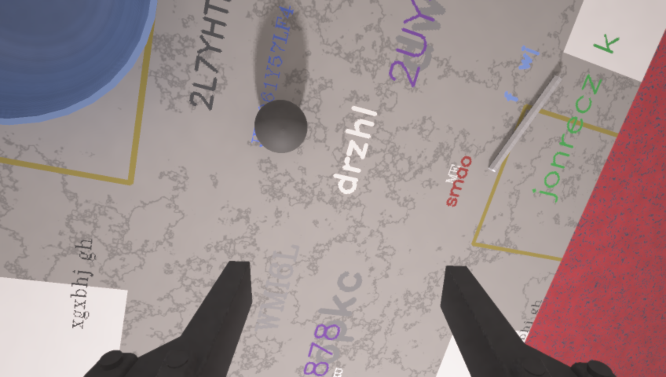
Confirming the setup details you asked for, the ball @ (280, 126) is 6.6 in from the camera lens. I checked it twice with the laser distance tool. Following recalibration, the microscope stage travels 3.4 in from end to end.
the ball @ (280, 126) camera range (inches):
6.6
